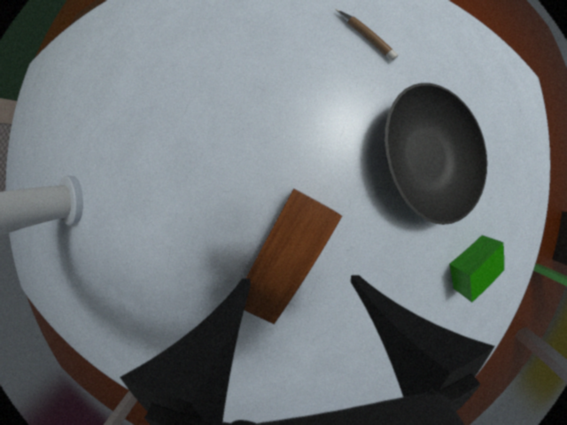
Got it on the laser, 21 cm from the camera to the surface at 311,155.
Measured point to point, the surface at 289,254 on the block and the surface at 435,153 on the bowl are 21 cm apart.
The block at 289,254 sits 18.1 cm from the camera.
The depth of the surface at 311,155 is 21 cm.
